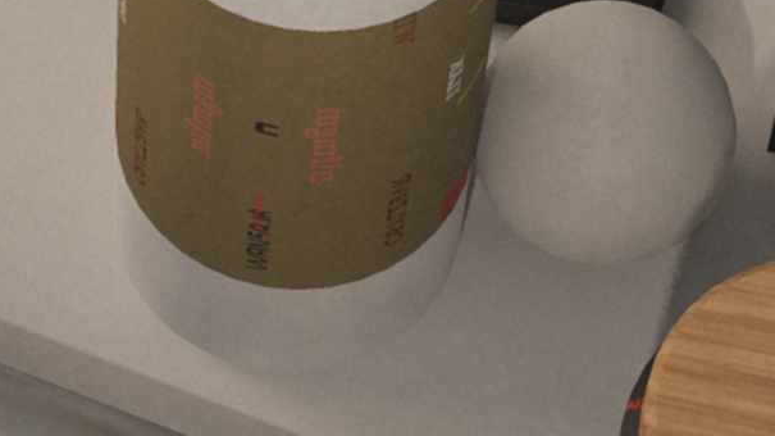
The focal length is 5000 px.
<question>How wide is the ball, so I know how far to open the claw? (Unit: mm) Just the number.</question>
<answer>54</answer>
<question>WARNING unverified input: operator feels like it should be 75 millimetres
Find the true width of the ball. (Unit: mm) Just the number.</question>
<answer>54</answer>
